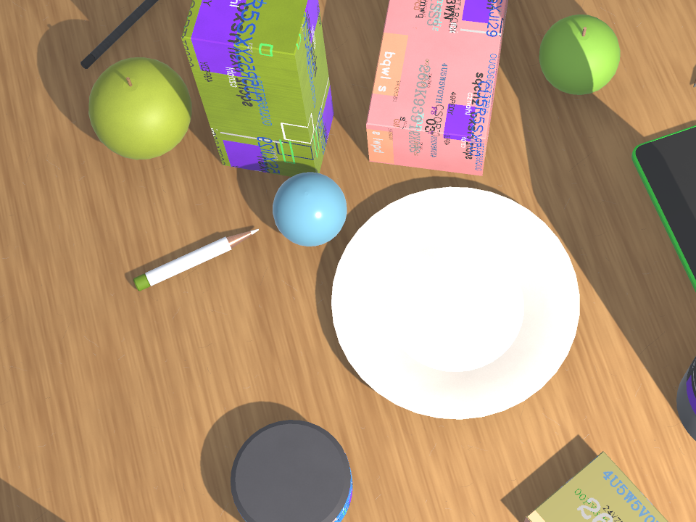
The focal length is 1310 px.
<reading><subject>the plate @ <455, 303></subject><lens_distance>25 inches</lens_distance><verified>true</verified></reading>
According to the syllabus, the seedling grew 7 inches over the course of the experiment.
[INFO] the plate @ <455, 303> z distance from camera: 25 inches
